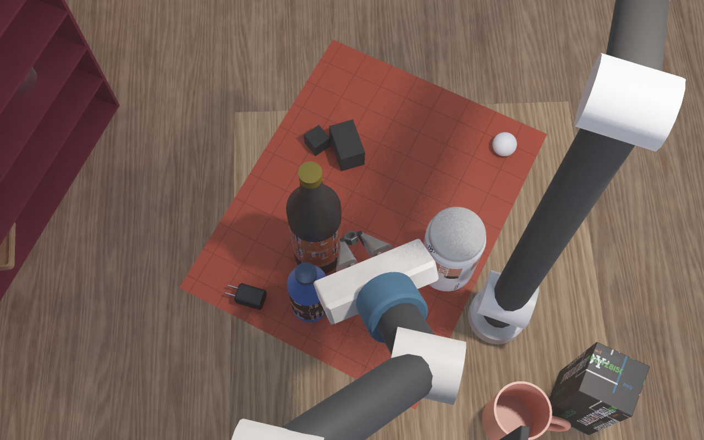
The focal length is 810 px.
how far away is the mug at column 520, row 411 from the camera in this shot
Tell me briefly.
119.2 centimeters or so.
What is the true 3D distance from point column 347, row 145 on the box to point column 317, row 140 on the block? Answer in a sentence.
The distance is about 5.5 centimeters.
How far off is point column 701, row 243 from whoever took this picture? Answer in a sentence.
The camera is 221.4 centimeters from point column 701, row 243.
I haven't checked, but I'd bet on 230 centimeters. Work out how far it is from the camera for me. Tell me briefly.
Approximately 221.4 centimeters.
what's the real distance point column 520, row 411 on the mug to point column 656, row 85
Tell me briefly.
Roughly 66.3 centimeters.
